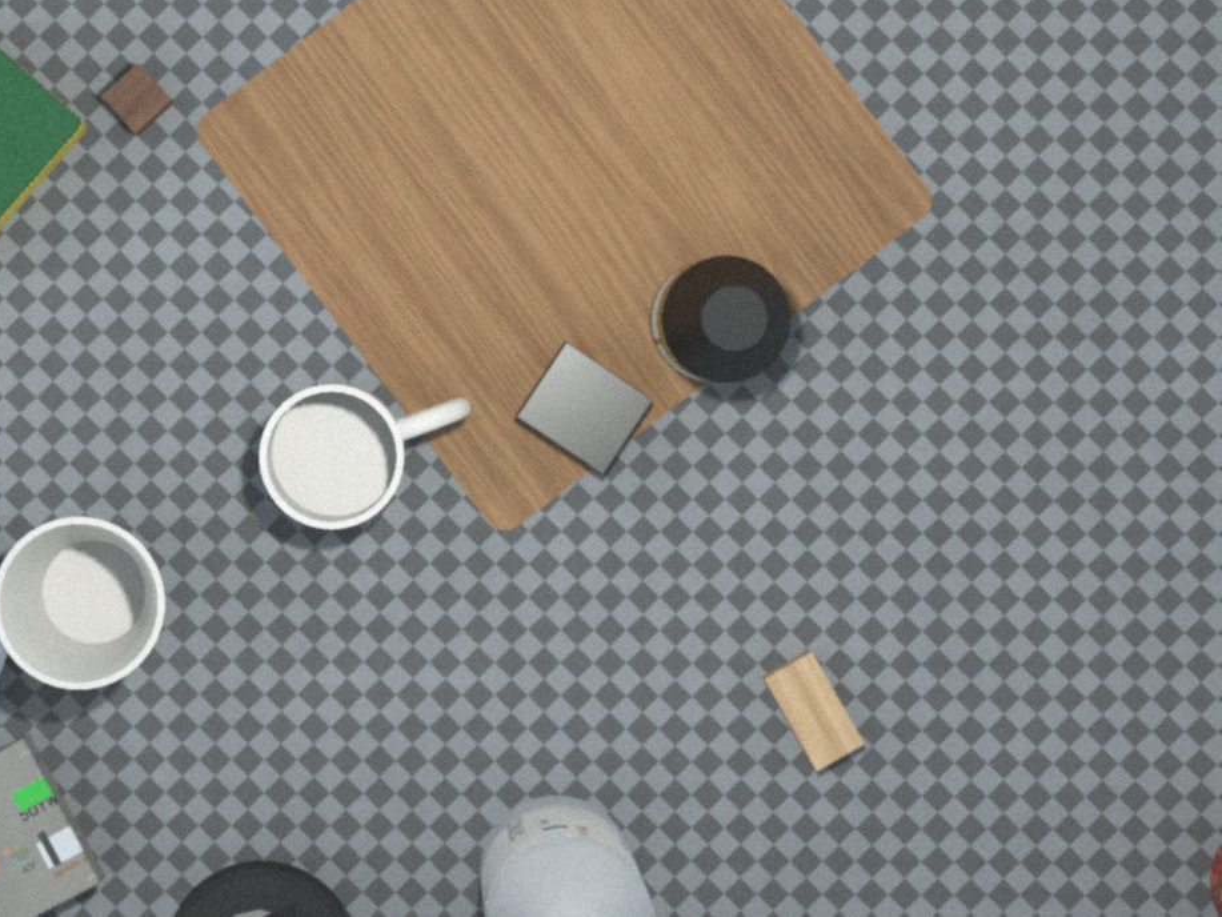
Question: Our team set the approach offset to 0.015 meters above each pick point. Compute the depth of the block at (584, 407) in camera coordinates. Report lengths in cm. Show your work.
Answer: Actual span ≈ 5.2 cm
Edges: (539, 378), (627, 436)
Span in pixels = √((627 − 539)² + (436 − 378)²) = 105 px
Focal length ≈ 3620 px
Depth = focal length × actual span ÷ span in pixels = 3620 × 5.2 ÷ 105 = 179.3 cm
